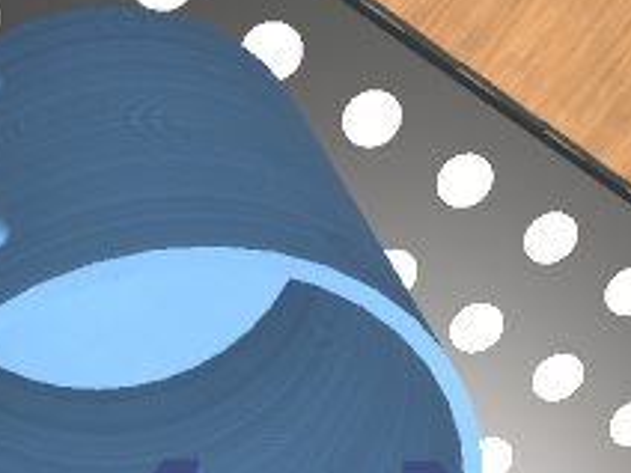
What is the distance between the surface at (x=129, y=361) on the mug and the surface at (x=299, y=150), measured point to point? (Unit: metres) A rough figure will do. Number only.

0.09

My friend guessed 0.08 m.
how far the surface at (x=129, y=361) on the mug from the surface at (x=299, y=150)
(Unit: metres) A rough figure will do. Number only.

0.09

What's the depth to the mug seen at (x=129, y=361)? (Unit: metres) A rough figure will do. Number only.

0.3

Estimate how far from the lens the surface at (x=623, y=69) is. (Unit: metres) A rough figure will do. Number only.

1.26

